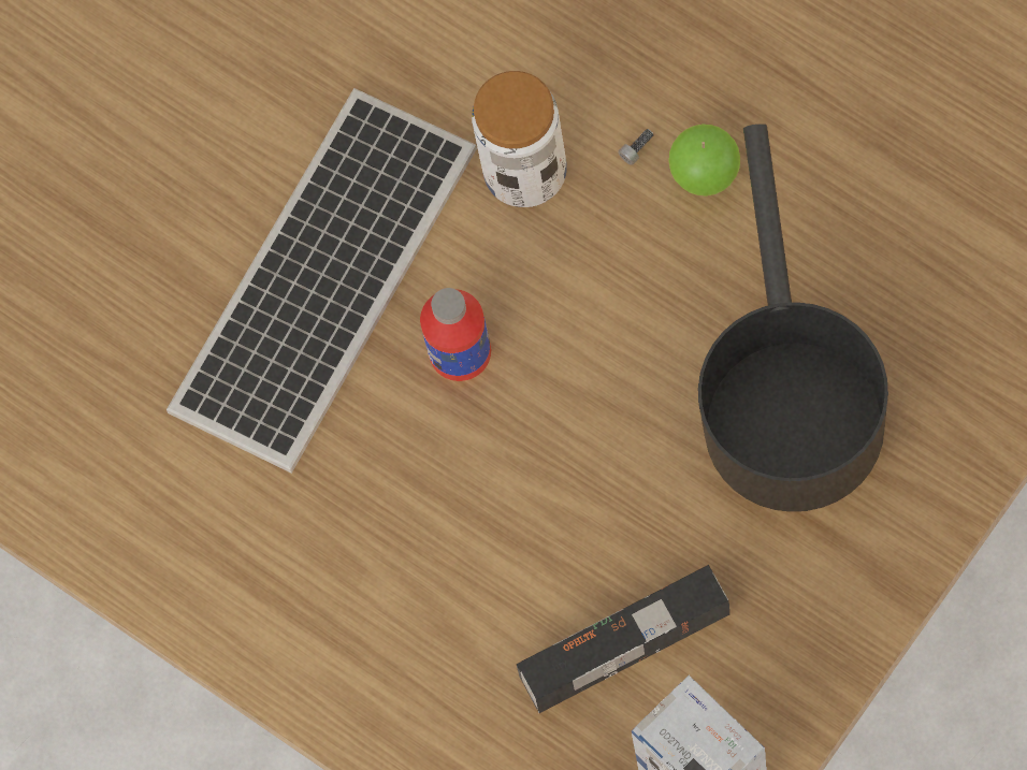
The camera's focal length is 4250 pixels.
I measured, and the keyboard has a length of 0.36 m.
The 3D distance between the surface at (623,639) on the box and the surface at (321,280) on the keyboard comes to 0.46 m.
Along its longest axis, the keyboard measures 0.36 m.
